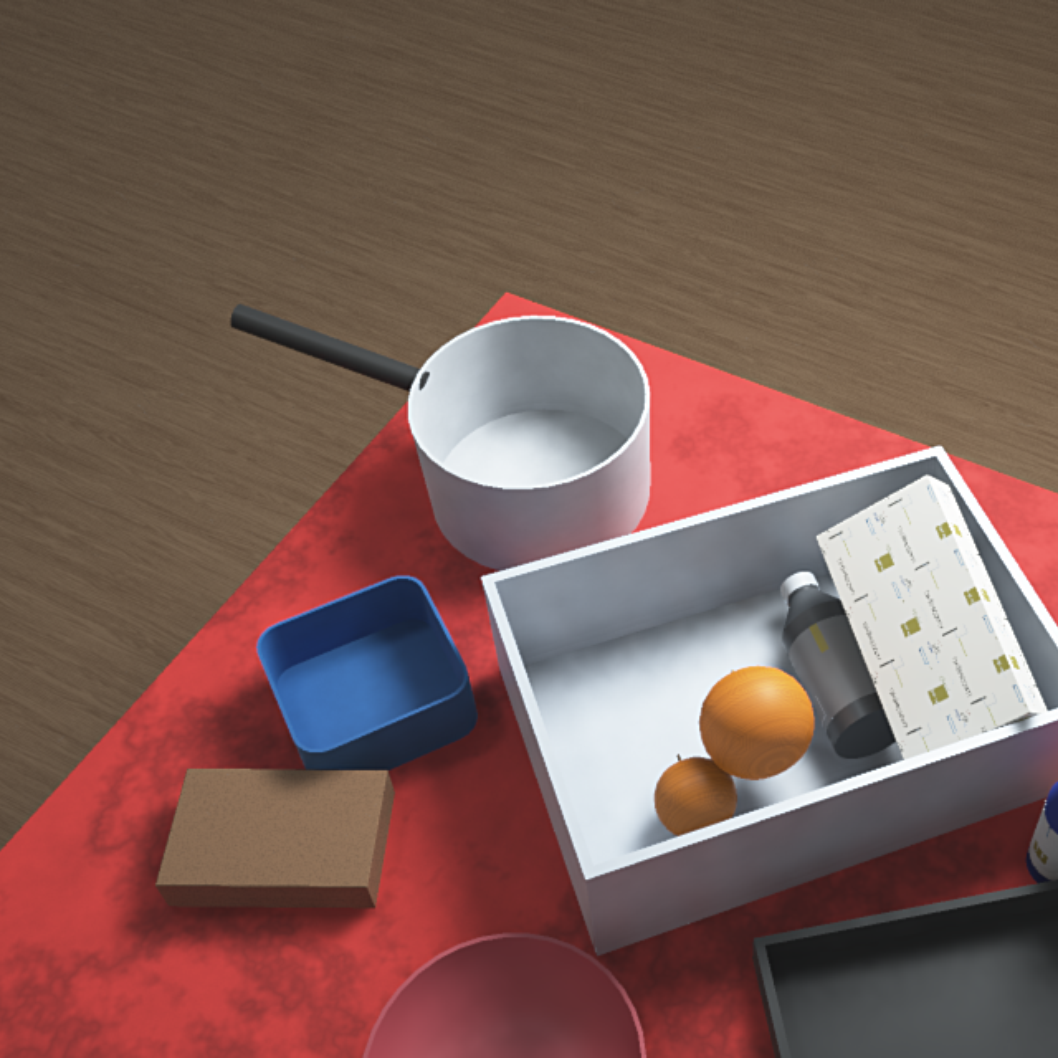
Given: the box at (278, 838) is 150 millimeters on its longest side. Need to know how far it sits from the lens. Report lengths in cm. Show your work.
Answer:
Actual size = 15.0 cm (your figure)
Edge pixels: (169, 838), (386, 838)
Apparent size = 386 - 169 = 217 px
Focal length ≈ 1460 px
Depth = focal length * actual size / apparent size = 1460 * 15.0 / 217 = 100.9 cm
